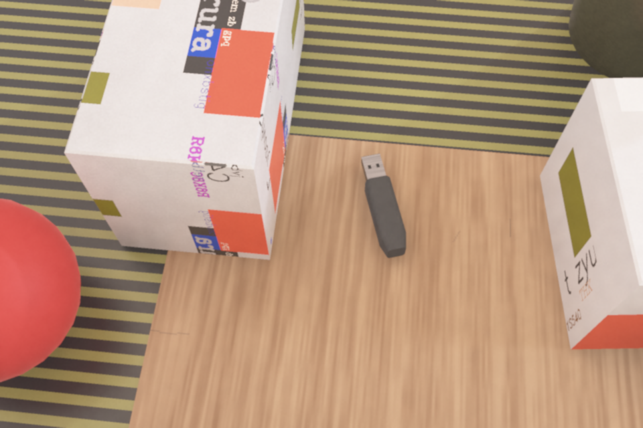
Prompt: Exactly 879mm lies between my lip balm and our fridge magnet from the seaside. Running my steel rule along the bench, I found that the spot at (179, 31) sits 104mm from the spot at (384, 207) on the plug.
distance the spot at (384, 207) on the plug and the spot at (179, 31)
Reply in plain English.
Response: 104mm, as you mentioned.

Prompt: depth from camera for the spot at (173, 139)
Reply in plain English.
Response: 231mm from the camera.

